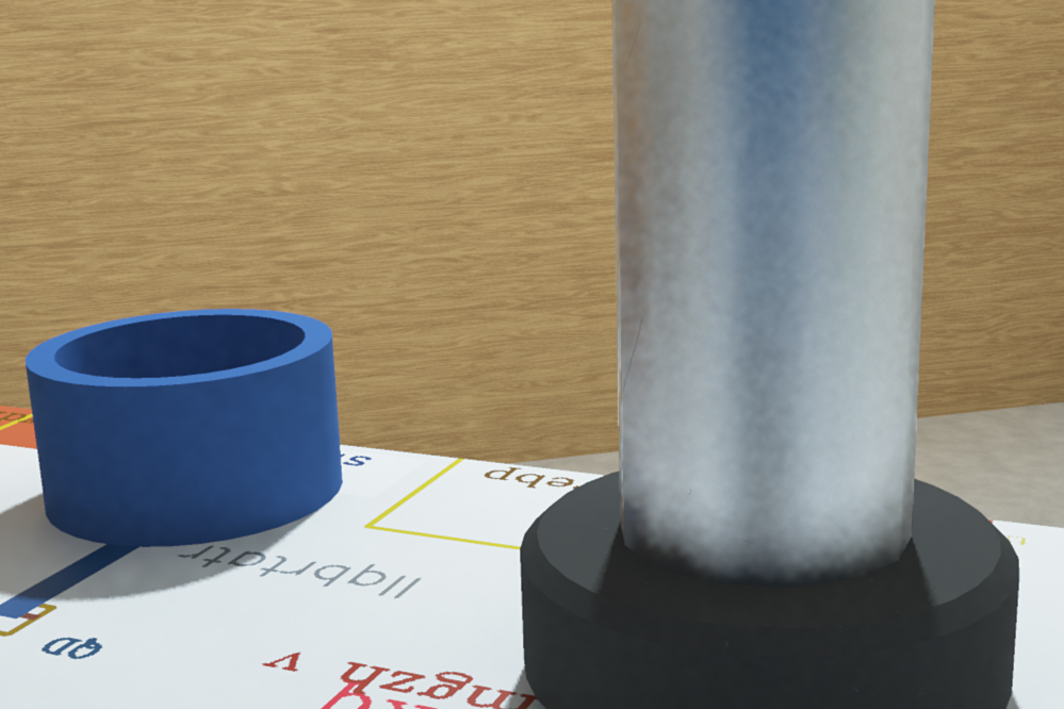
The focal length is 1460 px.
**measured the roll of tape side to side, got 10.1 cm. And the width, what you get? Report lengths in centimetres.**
10.1 cm

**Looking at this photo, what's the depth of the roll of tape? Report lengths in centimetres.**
46.5 cm

